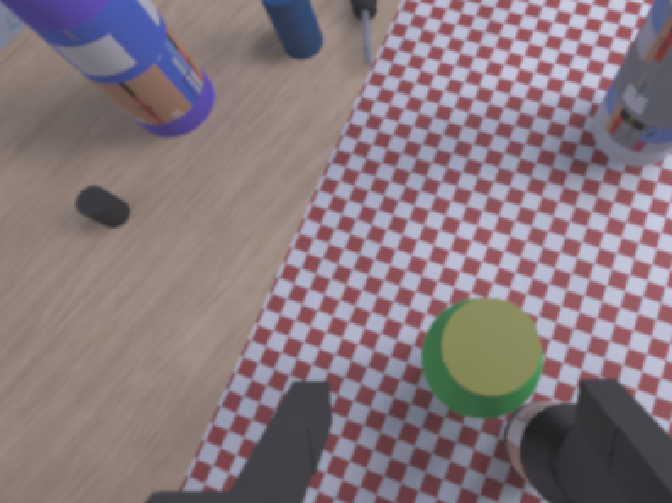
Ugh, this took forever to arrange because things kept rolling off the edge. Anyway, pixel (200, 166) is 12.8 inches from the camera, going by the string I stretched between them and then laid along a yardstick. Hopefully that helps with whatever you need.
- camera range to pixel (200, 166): 12.8 inches
